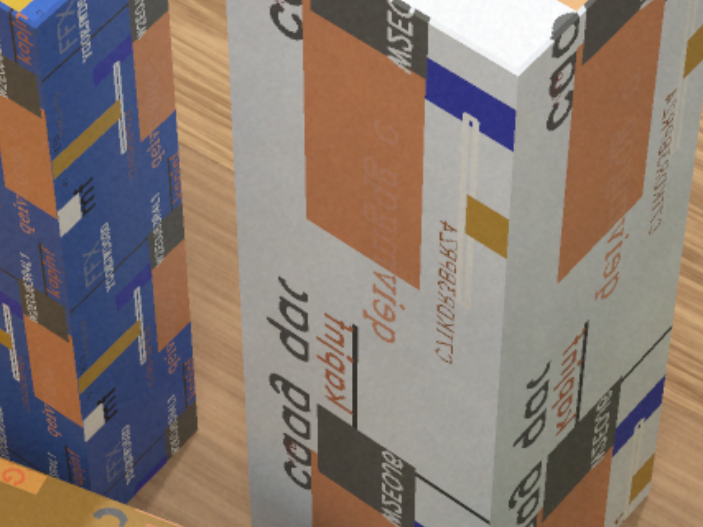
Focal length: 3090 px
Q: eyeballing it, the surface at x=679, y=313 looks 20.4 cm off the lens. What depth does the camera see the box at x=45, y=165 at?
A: 64 cm
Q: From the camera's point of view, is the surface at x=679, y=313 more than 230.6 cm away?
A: no
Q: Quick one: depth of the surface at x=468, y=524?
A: 67.7 cm
